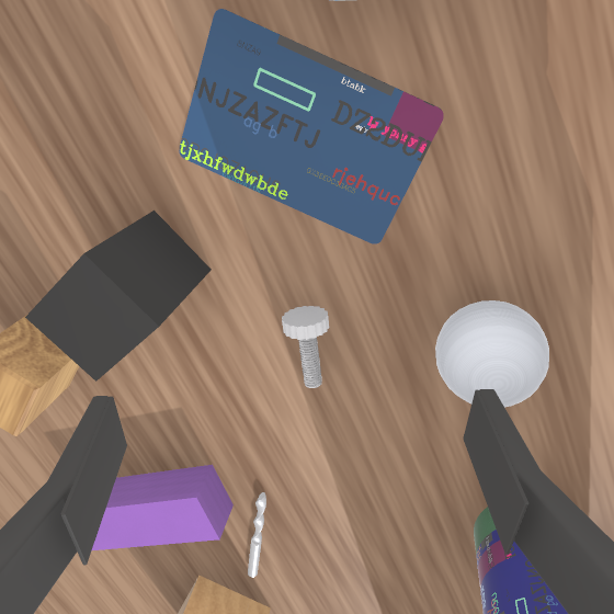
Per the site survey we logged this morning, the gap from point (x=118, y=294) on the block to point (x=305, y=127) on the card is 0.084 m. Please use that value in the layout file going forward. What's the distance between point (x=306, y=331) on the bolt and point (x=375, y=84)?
~0.089 m
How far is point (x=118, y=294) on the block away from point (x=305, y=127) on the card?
0.084 m
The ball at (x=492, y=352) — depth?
~0.162 m
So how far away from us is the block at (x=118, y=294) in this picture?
~0.162 m
